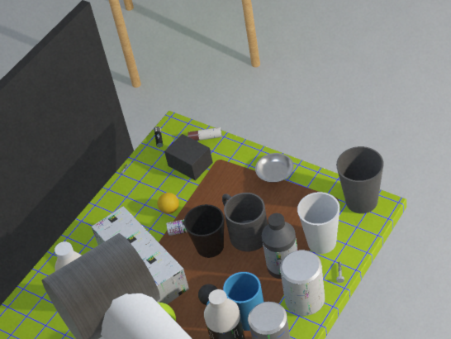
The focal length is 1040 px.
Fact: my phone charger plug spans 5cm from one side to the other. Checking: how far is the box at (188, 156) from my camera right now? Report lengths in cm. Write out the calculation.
Real size ≈ 9.0 cm
Edge pixels: (169, 146), (207, 167)
Size in pixels = √((207 − 169)² + (167 − 146)²) = 43 px
Distance from the camera = focal length × real size / size in pixels = 1040 × 9.0 / 43 = 217.7 cm
